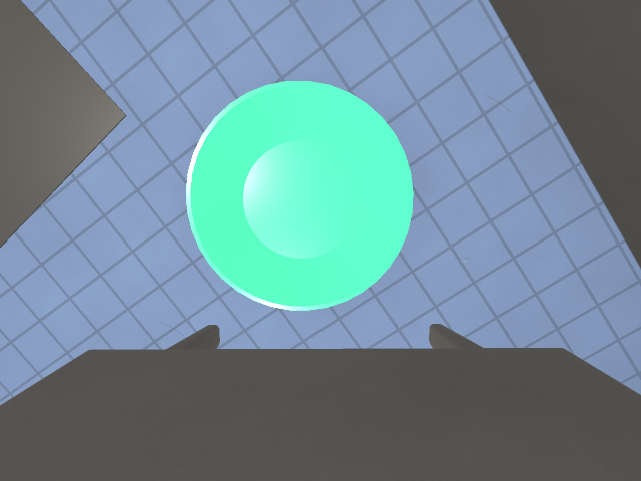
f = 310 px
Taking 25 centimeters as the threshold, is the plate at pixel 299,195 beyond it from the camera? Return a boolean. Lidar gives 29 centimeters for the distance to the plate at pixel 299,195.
True.
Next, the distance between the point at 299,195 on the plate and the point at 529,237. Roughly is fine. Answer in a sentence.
In the real scene, the point at 299,195 on the plate and the point at 529,237 are separated by 22 centimeters, point to point.
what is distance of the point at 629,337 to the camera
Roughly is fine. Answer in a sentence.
Relative to the camera, the point at 629,337 sits at a depth of 31 centimeters.
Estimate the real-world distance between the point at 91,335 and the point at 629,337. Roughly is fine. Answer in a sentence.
The straight-line distance between the point at 91,335 and the point at 629,337 is 55 centimeters.
